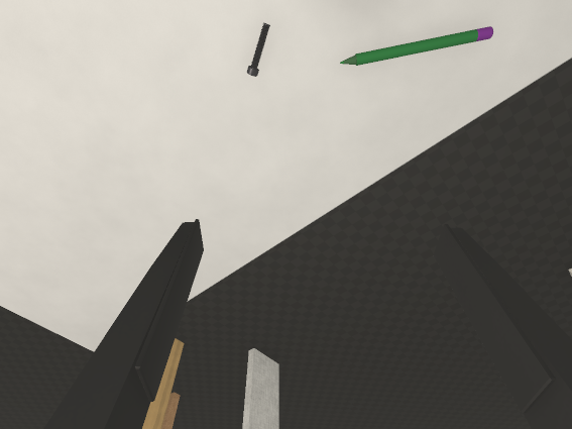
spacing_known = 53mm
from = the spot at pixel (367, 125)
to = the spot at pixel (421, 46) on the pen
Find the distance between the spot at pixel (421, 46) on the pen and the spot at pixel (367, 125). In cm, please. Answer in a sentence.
I get 5.3 cm.
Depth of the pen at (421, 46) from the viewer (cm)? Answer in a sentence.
The depth is 18.1 cm.
